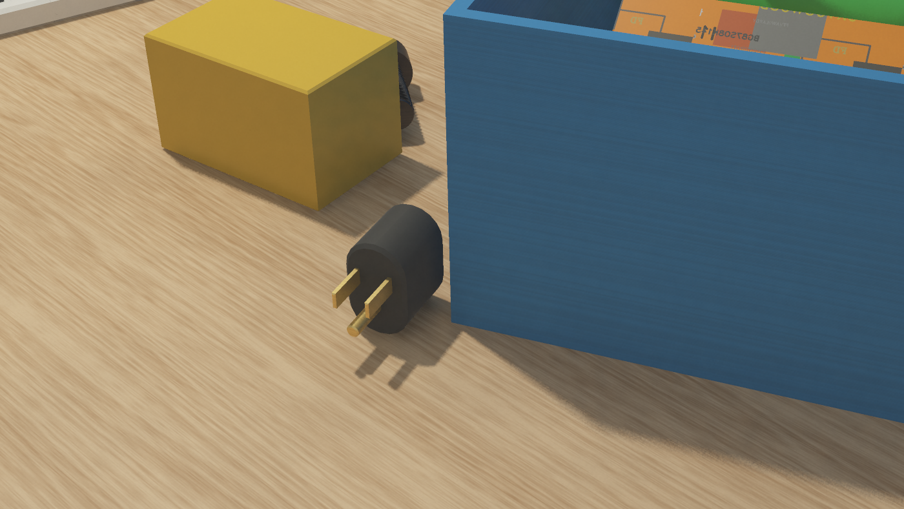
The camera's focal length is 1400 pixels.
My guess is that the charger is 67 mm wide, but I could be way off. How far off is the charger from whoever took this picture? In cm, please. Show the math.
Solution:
True size ≈ 4.3 cm
Edges: (355, 314), (434, 221)
Size in pixels = √((434 - 355)² + (314 - 221)²) = 122 px
Distance = focal length × true size / size in pixels = 1400 × 4.3 / 122 = 49.3 cm
